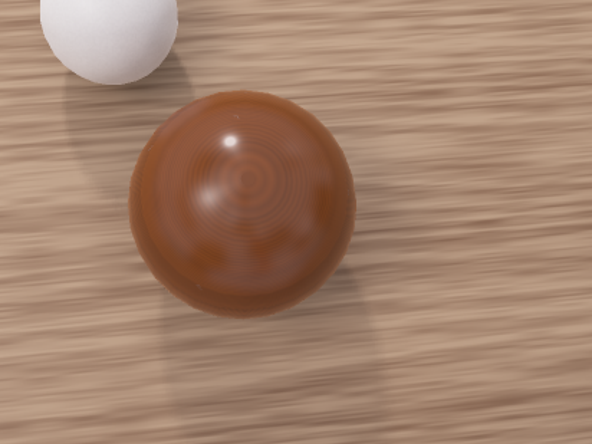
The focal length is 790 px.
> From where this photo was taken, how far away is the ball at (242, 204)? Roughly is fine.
20 centimeters.
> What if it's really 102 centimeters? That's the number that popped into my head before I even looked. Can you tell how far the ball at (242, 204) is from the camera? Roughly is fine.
20 centimeters.
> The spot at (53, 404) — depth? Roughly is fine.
25 centimeters.
